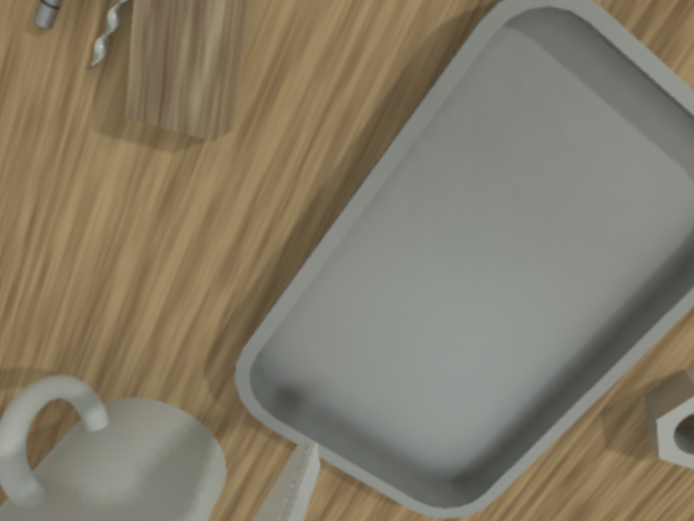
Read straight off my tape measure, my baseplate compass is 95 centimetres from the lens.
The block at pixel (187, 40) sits 23.2 centimetres from the camera.
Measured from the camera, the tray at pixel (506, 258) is 26.2 centimetres away.
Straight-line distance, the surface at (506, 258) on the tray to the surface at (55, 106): 19 centimetres.
